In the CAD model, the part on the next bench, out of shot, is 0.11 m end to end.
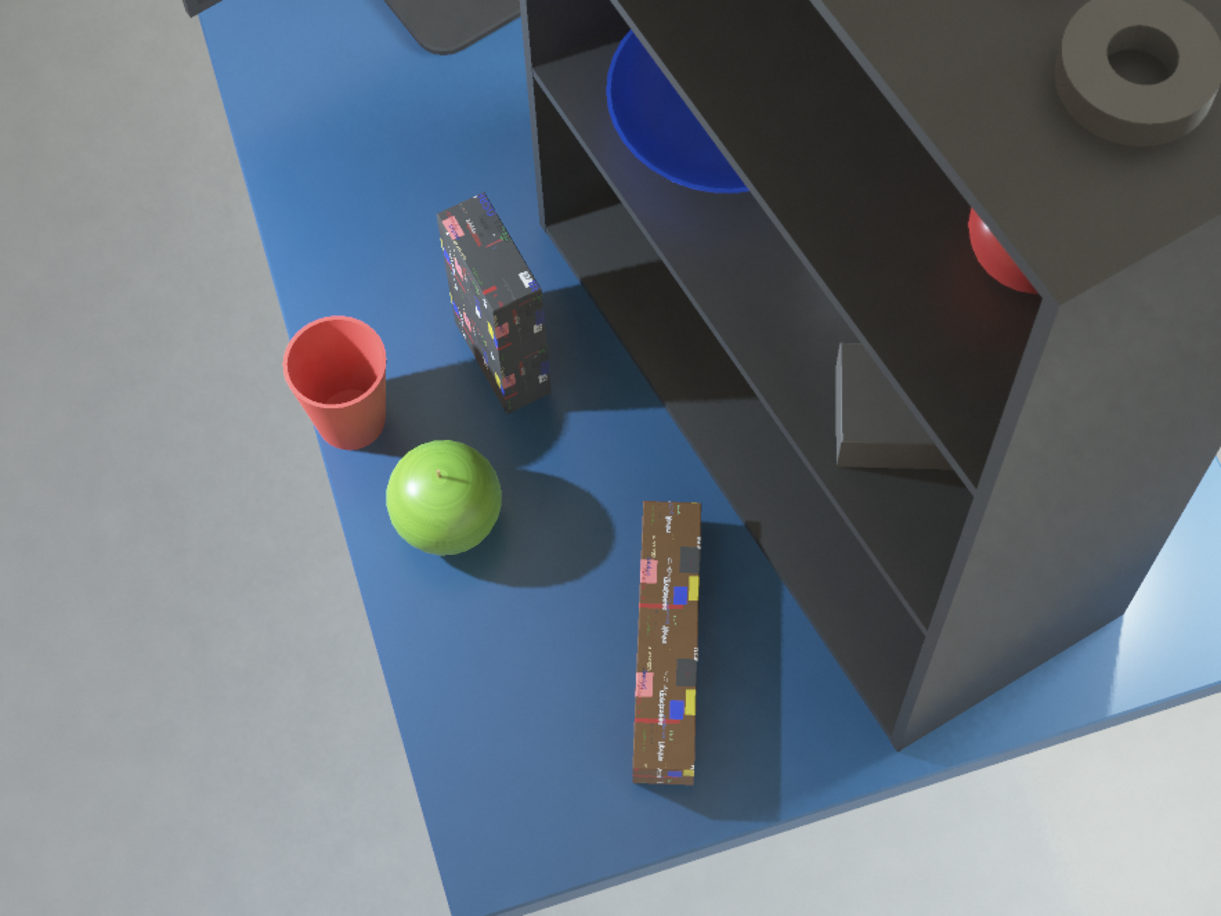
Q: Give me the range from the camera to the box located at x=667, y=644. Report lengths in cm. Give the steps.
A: Physical span ≈ 20.5 cm
Opposite edges: (662, 784), (673, 503)
Apparent span = √((673 − 662)² + (784 − 503)²) = 281 px
Focal length ≈ 2180 px
Depth = focal length × physical span ÷ apparent span = 2180 × 20.5 ÷ 281 = 159.0 cm
